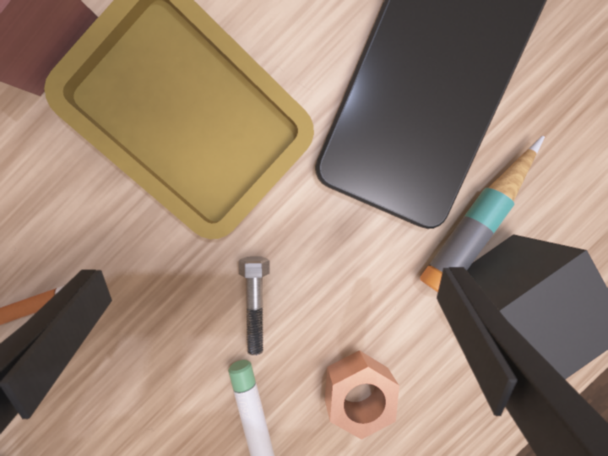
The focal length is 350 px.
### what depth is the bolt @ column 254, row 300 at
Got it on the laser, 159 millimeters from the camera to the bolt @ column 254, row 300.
159 millimeters, as you mentioned.

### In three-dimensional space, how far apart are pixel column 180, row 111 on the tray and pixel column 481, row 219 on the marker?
I get 141 millimeters.

